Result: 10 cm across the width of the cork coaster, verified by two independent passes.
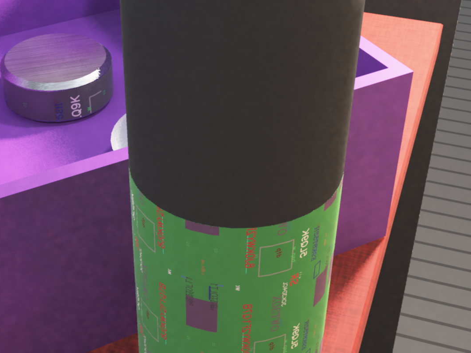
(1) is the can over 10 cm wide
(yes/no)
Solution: no
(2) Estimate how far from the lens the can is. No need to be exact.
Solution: 65 cm
